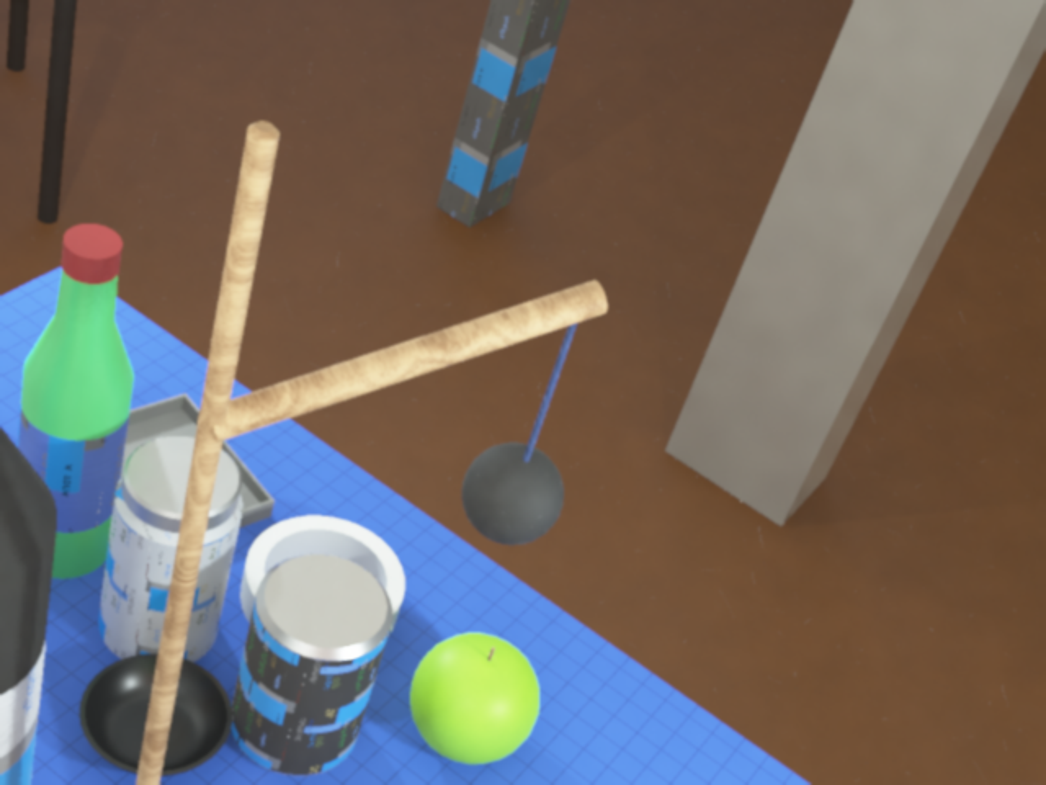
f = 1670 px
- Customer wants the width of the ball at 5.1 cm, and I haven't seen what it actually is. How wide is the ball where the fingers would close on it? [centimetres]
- 4.3 cm
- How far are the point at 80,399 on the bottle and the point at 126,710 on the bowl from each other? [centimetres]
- 17.7 cm
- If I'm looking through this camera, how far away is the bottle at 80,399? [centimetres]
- 90.8 cm
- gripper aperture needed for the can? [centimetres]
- 7.2 cm
